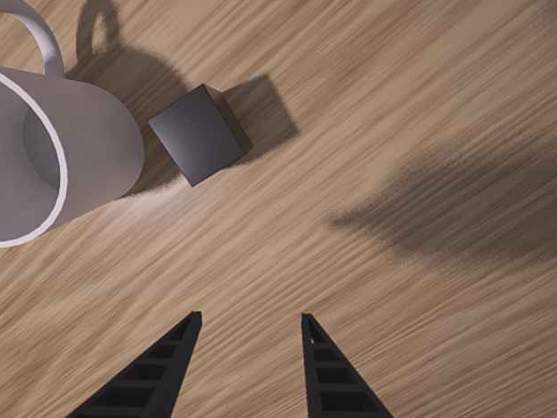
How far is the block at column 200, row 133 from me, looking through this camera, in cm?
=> 16.6
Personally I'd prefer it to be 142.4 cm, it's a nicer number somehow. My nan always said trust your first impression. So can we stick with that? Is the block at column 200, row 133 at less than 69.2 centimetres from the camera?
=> Yes.
